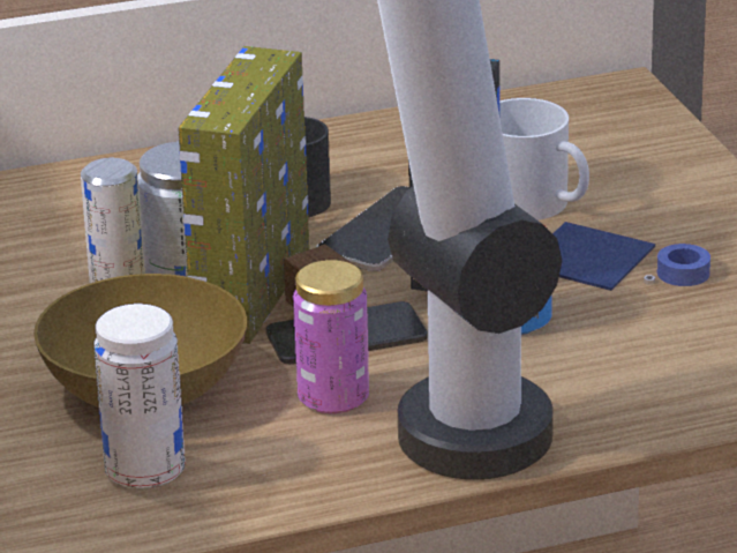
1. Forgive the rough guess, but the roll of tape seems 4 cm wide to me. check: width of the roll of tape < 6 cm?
yes
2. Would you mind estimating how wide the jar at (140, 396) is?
7 cm
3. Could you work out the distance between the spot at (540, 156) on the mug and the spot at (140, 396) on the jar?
60 cm
